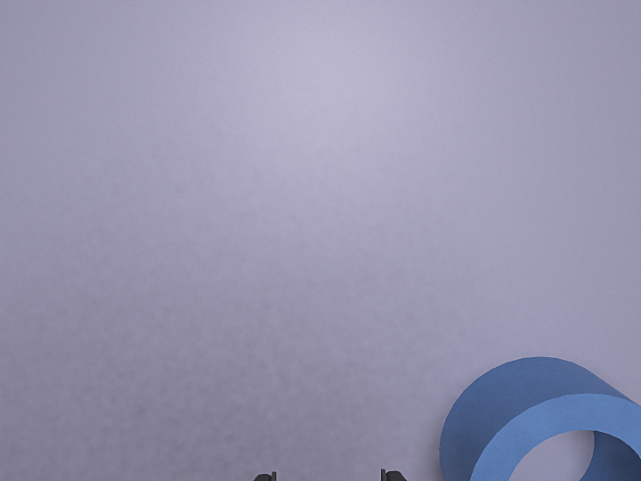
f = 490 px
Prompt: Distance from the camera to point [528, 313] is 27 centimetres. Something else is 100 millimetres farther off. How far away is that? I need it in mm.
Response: 370 millimetres

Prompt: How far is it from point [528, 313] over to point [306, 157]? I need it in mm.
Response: 148 millimetres

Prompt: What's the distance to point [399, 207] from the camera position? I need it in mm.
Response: 259 millimetres

